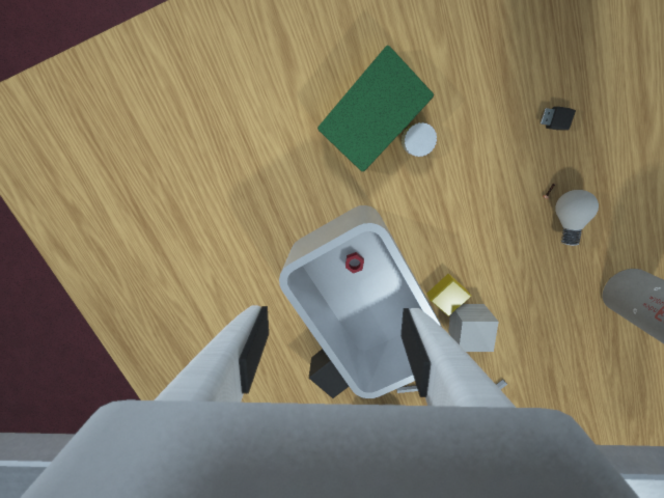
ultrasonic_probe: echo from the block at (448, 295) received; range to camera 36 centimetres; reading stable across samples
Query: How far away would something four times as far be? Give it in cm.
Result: Going by the figure you gave, it's 144 centimetres.
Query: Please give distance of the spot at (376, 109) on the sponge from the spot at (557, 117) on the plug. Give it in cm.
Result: Between the spot at (376, 109) on the sponge and the spot at (557, 117) on the plug, the distance is 17 centimetres.
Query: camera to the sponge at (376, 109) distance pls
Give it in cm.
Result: The depth of the sponge at (376, 109) is 29.2 centimetres.
